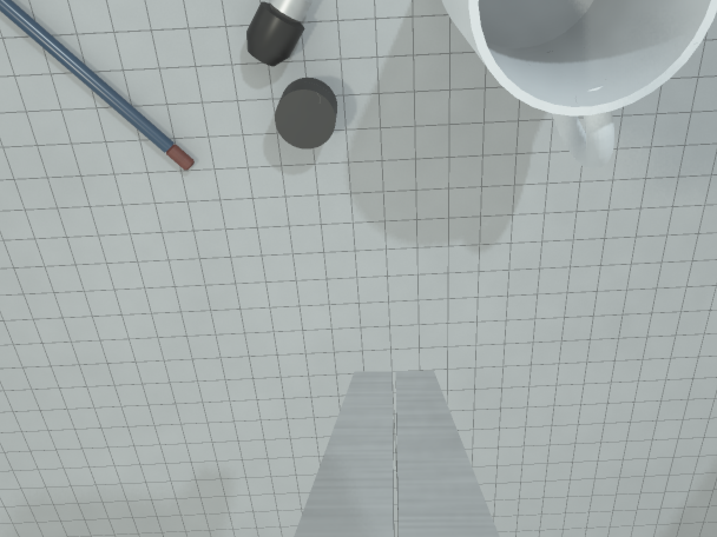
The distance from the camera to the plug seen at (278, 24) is 0.28 m.
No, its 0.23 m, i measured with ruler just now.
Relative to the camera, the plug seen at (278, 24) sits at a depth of 0.23 m.
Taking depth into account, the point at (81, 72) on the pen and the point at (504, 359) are 0.23 m apart.
